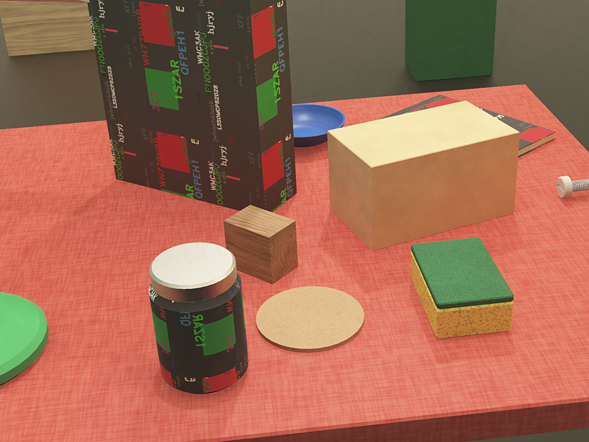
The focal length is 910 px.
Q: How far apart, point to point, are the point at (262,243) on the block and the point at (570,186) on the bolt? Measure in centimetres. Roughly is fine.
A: ~34 cm
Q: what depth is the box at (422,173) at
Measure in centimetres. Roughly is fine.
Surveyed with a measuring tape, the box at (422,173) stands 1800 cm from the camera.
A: 1800 cm can't be right. It looks like about 85 cm.
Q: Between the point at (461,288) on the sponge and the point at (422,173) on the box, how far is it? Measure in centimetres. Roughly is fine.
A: ~15 cm
